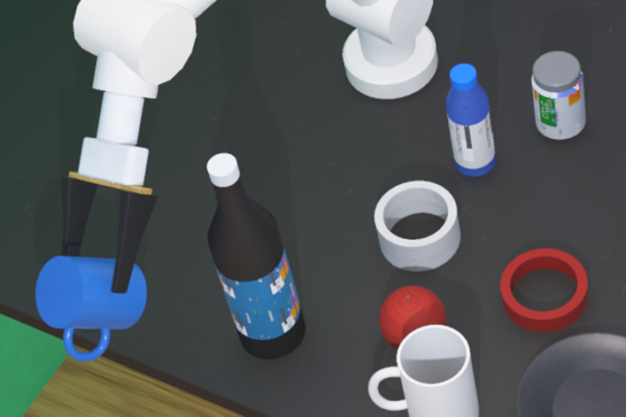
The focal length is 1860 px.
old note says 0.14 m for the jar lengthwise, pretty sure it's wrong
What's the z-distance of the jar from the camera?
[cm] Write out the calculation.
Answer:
Physical span ≈ 10.9 cm
Opposite edges: (555, 51), (561, 138)
Span in pixels = √((561 - 555)² + (138 - 51)²) = 87 px
Distance = focal length · physical span / span in pixels = 1860 · 10.9 / 87 = 233.0 cm
